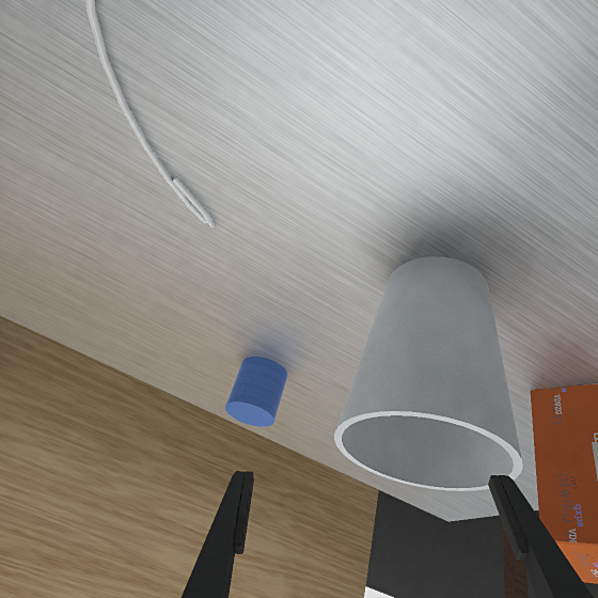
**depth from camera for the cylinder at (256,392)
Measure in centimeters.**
31

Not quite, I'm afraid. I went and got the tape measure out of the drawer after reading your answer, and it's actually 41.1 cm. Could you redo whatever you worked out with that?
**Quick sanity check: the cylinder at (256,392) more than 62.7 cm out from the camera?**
no

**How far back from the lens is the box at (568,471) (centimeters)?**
31.5

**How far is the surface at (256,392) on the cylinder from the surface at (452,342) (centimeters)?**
21.9

